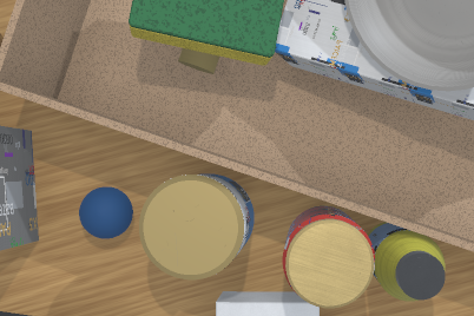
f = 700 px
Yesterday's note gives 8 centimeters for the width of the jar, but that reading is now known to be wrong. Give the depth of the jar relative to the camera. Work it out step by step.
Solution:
Physical size: about 6.4 cm
Edges: (292, 224), (361, 292)
Size in pixels = sqrt((361 - 292)^2 + (292 - 224)^2) = 97 px
Distance from the camera = focal length * physical size / size in pixels = 700 * 6.4 / 97 = 46.2 cm
